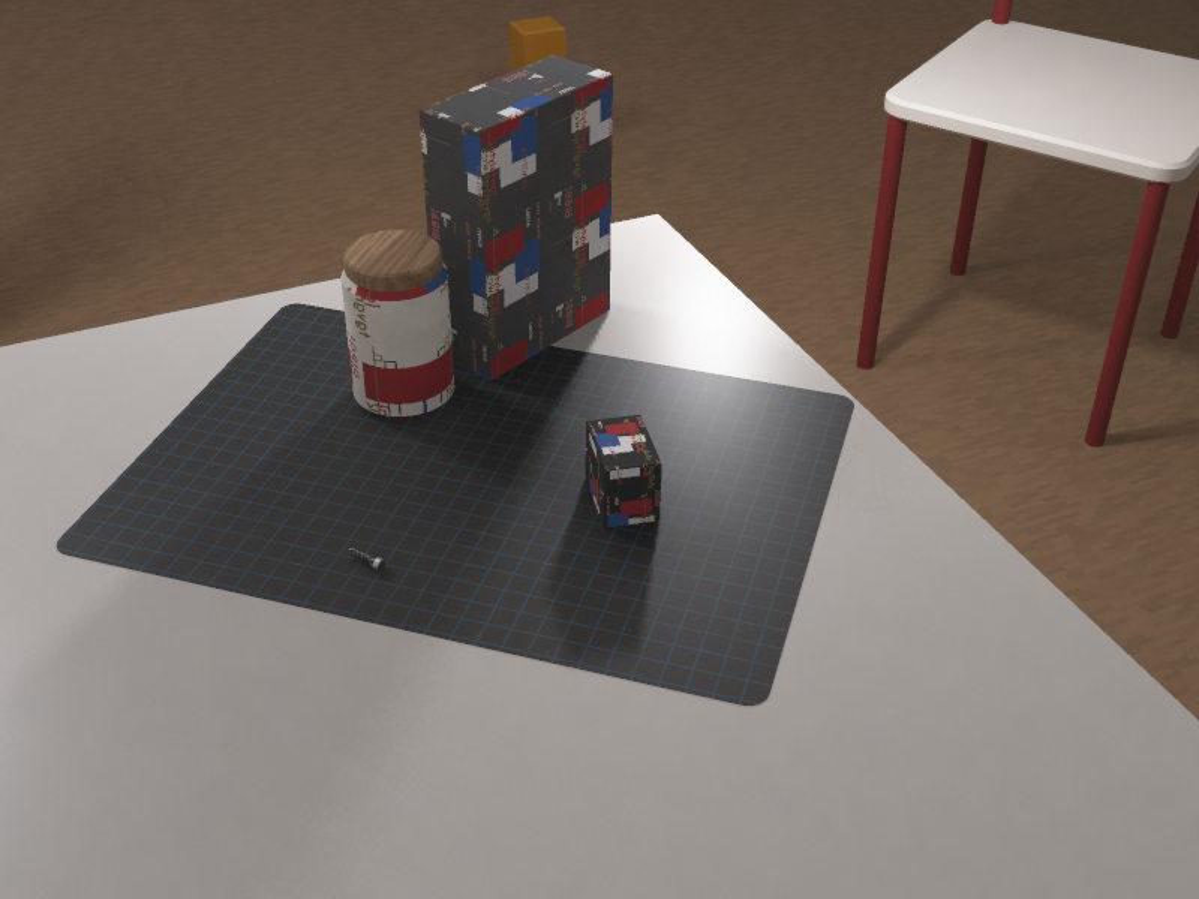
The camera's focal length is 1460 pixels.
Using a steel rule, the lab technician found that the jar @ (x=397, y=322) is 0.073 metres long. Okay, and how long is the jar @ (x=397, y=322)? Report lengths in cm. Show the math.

Actual size = 7.3 cm (your figure)
There's nothing to calculate: the length is 7.3 cm.
